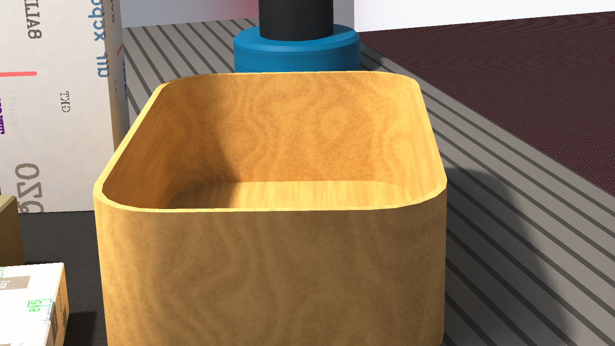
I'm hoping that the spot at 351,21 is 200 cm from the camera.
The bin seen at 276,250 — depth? About 43.6 cm.
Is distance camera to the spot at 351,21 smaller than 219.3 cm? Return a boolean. False
